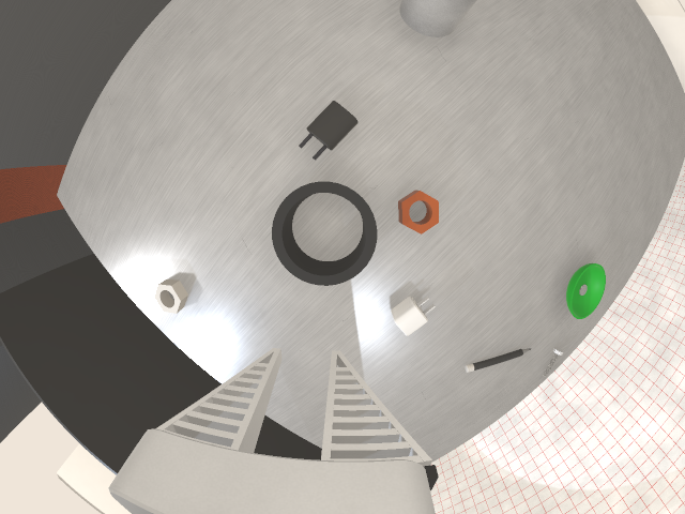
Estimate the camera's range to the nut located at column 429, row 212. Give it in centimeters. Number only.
26.9
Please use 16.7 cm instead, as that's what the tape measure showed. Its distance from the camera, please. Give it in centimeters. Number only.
16.7
